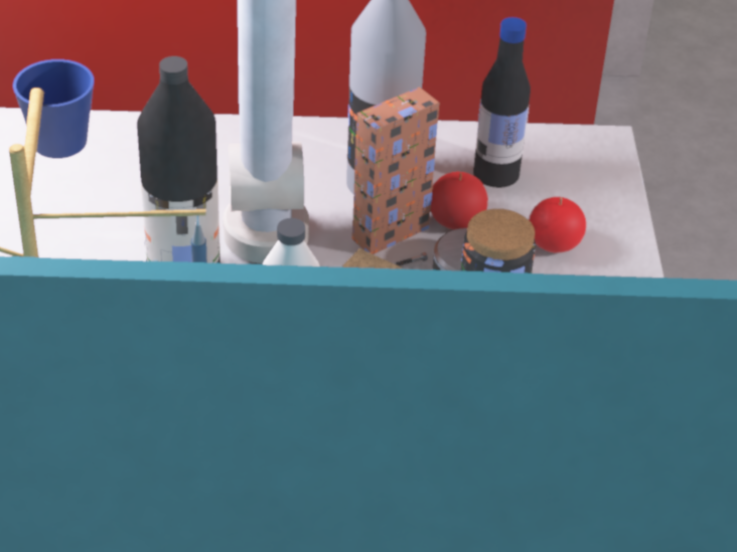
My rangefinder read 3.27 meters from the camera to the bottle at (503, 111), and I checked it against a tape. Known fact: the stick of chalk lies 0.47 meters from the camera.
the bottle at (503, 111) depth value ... 3.27 meters.
